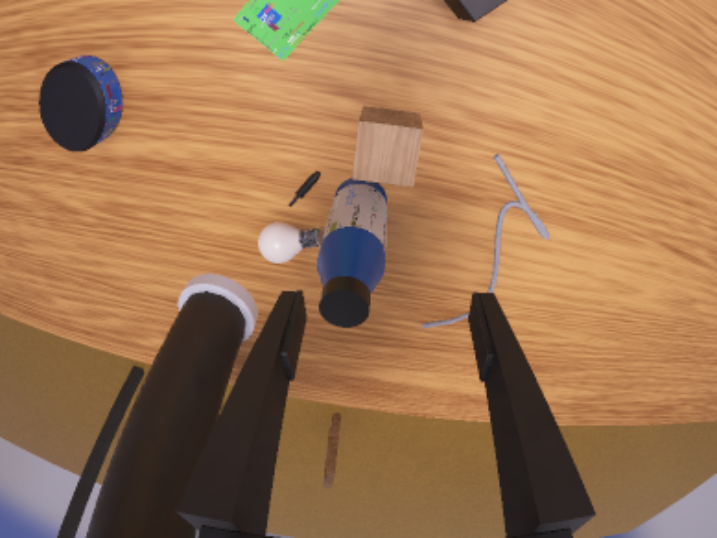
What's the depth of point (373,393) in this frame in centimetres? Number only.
51.3
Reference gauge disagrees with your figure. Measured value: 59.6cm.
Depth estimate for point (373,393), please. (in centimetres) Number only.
59.6
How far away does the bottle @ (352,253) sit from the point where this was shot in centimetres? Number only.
29.3
